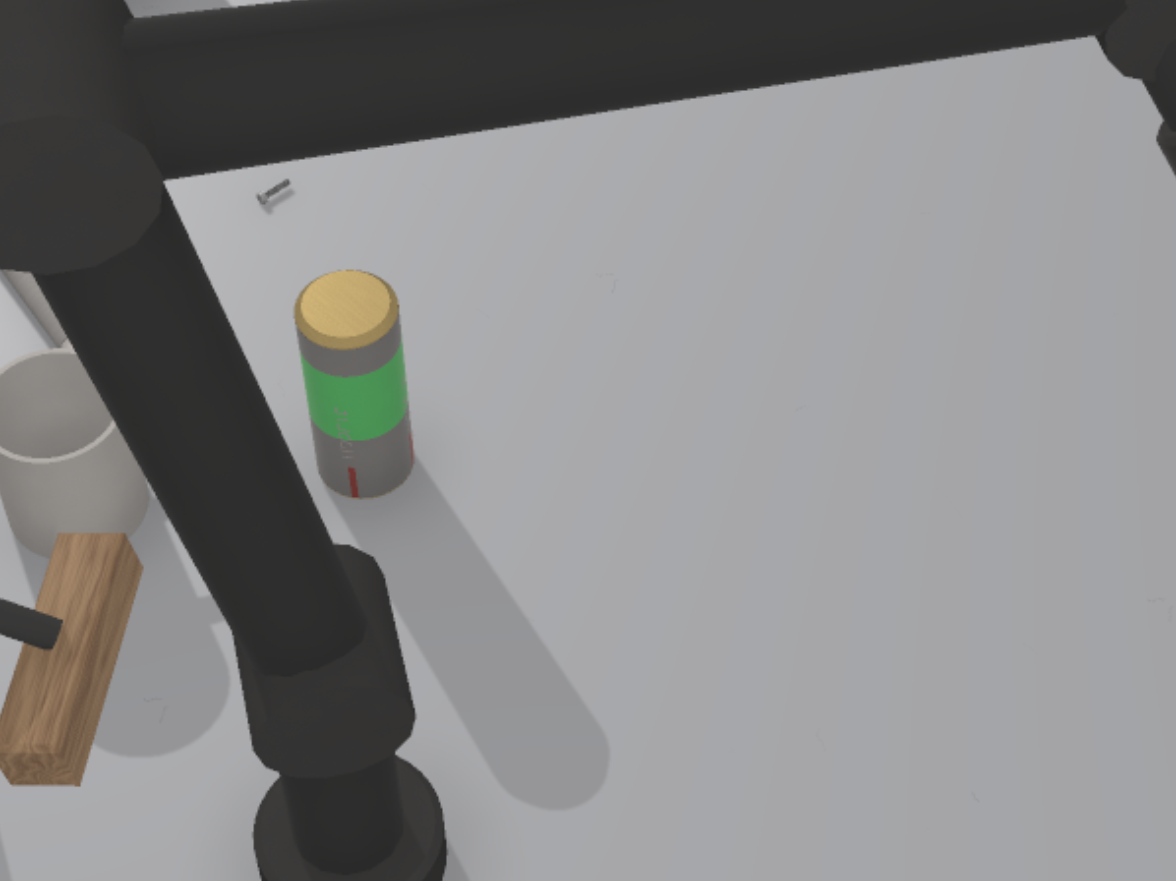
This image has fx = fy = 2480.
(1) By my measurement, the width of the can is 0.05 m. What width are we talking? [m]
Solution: 0.05
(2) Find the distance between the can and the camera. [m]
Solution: 1.25
